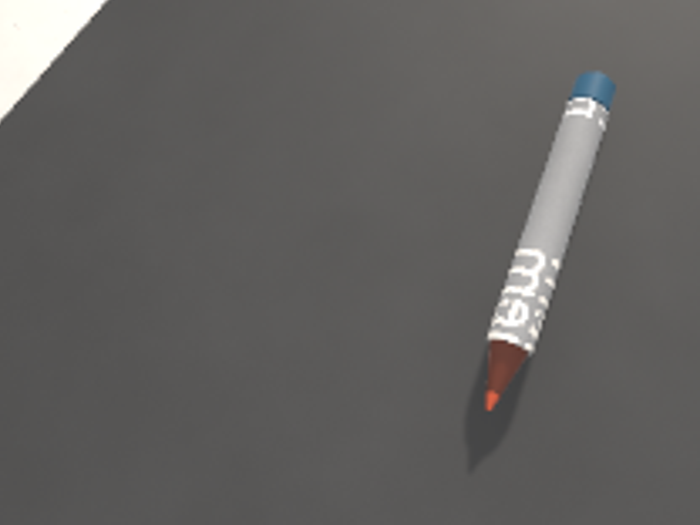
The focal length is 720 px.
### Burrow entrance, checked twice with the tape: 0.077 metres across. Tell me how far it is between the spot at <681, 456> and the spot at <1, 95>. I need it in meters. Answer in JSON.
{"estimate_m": 1.434}

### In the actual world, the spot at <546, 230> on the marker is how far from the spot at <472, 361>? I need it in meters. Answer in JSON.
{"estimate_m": 0.043}

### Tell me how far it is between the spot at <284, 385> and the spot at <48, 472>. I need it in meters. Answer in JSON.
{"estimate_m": 0.068}

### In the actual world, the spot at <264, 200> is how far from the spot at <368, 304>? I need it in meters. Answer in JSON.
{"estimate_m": 0.049}

